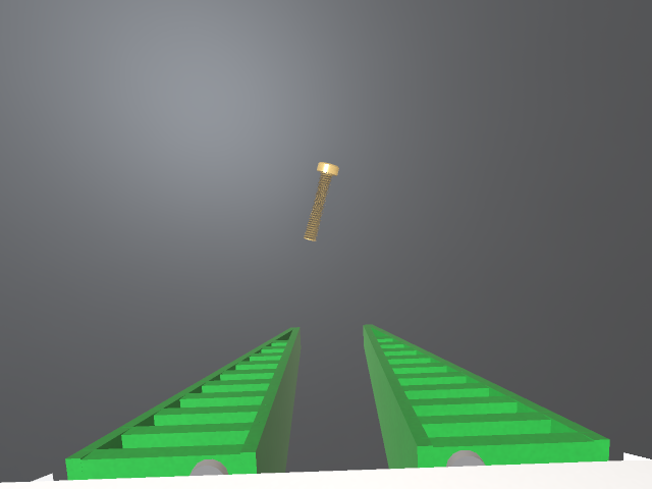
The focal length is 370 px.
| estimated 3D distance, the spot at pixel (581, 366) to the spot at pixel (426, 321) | 156 mm |
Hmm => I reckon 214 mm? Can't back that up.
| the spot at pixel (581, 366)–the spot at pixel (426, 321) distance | 156 mm |
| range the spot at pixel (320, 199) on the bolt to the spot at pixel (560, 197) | 218 mm |
